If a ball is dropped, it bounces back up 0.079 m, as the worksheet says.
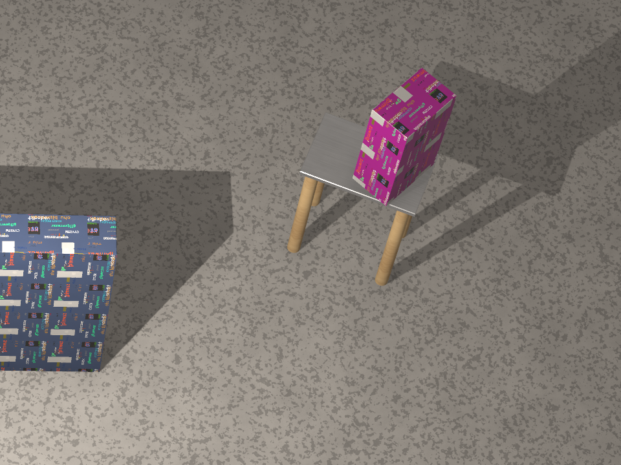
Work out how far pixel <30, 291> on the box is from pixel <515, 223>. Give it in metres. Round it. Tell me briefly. approx 0.8 m
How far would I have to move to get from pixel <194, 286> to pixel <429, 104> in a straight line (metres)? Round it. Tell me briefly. It comes to 0.5 m.
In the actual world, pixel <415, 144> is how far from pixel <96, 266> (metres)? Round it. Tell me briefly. About 0.5 m, straight-line.
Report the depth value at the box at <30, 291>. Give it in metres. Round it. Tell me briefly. Depth: 3.3 m.
